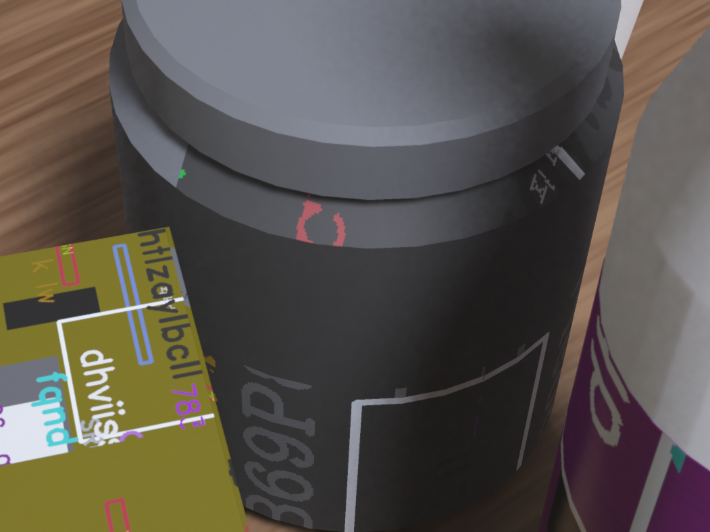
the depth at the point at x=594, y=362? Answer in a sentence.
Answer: Its depth is about 7.2 inches.
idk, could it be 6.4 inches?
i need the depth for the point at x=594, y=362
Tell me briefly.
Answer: 7.2 inches from the camera.
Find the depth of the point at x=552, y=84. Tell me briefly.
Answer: Looks like 8.6 inches.
